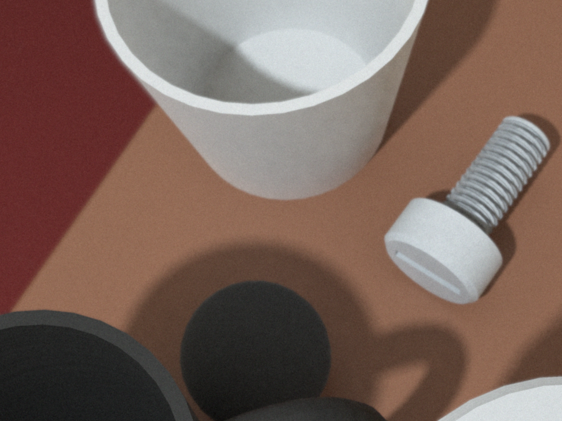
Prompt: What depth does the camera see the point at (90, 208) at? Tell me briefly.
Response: The camera sees the point at (90, 208) at a depth of 37.1 cm.

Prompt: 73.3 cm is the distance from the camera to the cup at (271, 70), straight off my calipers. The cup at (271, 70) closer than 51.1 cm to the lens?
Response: no

